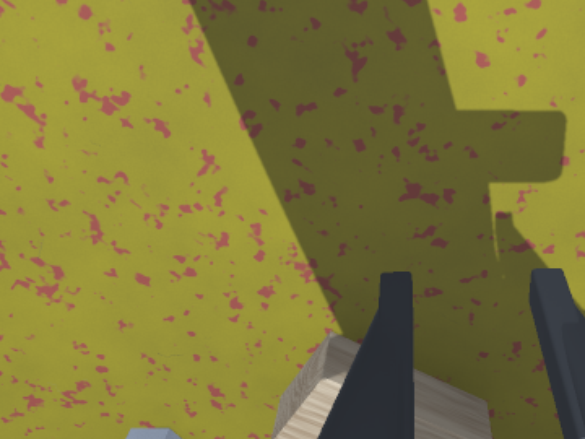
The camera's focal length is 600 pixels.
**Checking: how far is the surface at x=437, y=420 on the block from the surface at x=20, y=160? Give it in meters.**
0.192

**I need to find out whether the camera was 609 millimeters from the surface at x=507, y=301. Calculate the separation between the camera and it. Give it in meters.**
0.243

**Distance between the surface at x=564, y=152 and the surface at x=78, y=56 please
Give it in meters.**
0.171

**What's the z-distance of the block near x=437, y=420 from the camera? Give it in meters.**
0.254

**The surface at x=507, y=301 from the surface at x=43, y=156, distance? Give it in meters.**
0.188

